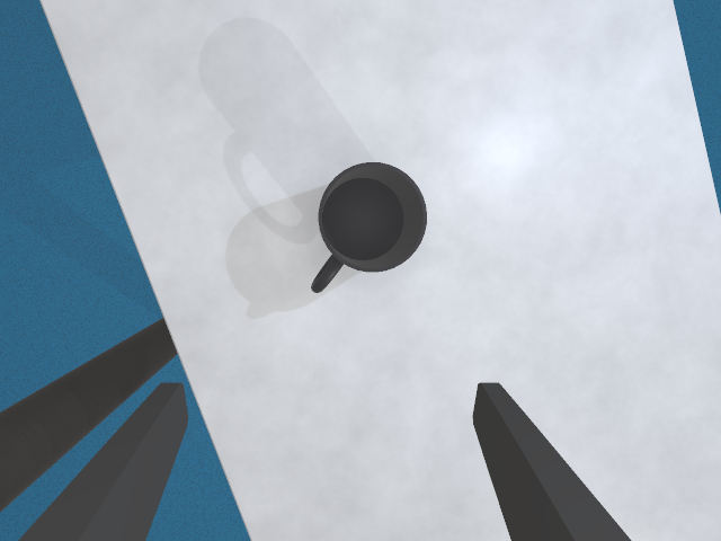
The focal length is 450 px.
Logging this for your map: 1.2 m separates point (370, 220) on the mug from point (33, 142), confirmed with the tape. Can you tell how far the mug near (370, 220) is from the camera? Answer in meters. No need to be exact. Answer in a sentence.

The depth is 0.45 m.

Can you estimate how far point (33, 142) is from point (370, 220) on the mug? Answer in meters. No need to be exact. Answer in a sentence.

That's given as 1.2 m.

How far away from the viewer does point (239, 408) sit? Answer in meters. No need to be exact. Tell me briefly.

0.46 m from the camera.

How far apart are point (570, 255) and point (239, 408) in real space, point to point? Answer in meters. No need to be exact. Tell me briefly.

Straight line: 0.38 m.

